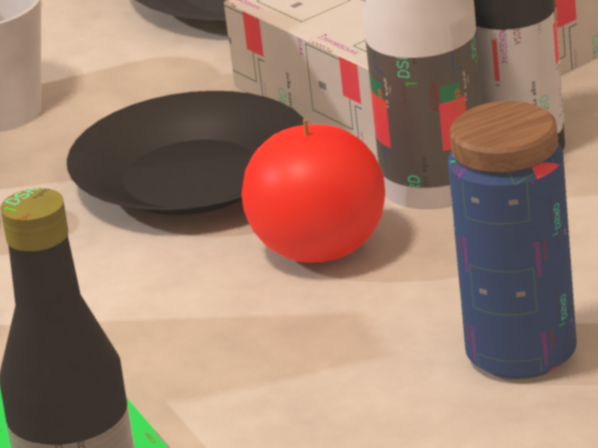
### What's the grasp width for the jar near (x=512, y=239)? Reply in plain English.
6 centimetres, roughly.

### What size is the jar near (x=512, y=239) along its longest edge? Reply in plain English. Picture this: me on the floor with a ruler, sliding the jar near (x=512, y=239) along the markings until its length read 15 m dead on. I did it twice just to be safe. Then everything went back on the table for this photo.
It looks closer to 15 centimetres, so I'd double-check that 15 m.

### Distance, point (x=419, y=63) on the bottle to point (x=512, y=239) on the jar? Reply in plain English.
It's about 21 centimetres.

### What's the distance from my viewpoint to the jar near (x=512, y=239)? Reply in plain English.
The jar near (x=512, y=239) sits about 160 centimetres away.

